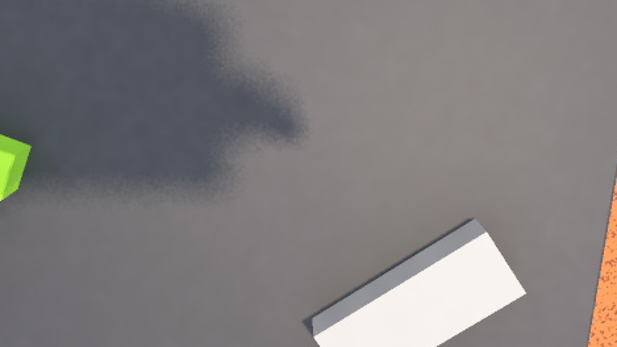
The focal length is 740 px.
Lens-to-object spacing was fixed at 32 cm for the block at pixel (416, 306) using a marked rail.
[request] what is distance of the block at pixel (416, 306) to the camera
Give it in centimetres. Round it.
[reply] 32 cm
